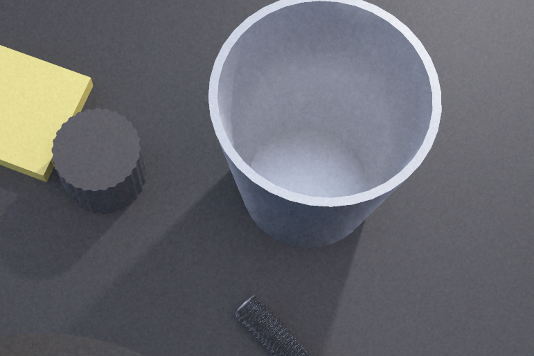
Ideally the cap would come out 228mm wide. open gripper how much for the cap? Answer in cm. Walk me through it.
Depth: about 40.0 cm
Edges: (59, 176), (140, 146)
Apparent size = sqrt((140 - 59)^2 + (176 - 146)^2) = 86 px
Focal length: about 1030 px
Physical size = depth * apparent size / focal length = 40.0 * 86 / 1030 = 3.3 cm
